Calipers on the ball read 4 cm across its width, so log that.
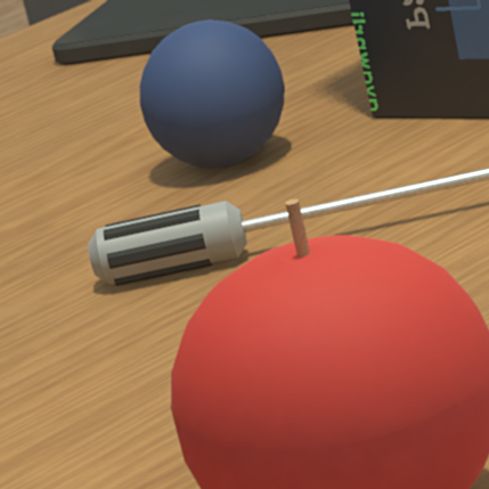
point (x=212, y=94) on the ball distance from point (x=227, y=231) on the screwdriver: 7 cm
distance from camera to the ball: 57 cm
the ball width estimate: 4 cm
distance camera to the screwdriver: 52 cm
